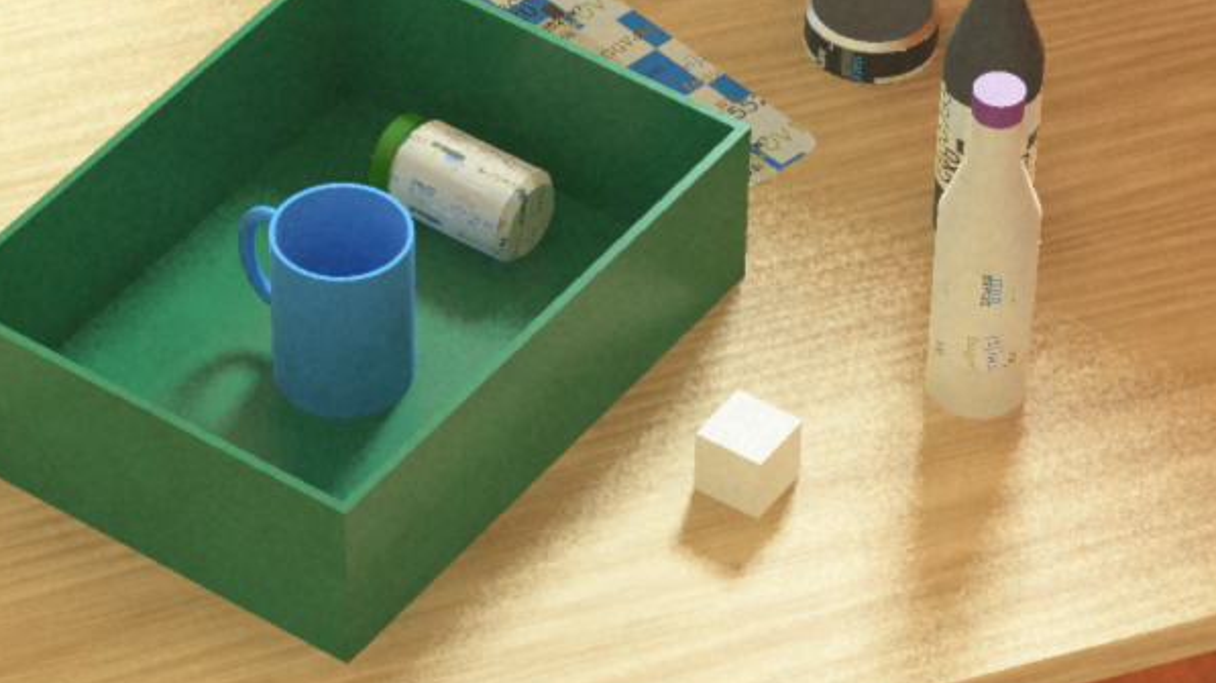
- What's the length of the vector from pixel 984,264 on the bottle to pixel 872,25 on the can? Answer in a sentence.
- The straight-line distance between pixel 984,264 on the bottle and pixel 872,25 on the can is 0.33 metres.
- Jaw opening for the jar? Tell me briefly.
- In reality, the jar is 0.06 metres wide.
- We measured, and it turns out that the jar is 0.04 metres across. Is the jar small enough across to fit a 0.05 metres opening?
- Yes
